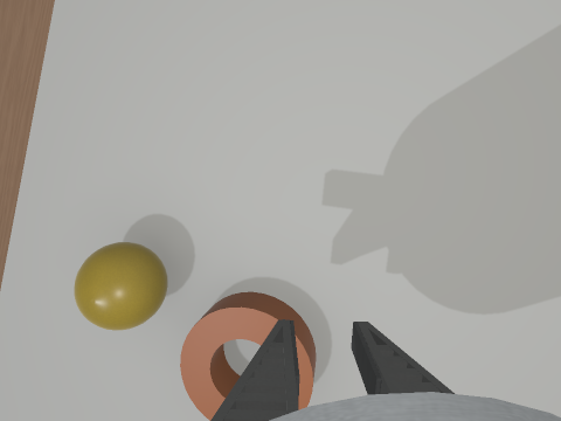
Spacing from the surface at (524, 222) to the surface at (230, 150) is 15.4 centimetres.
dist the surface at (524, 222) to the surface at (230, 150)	15.4 centimetres.
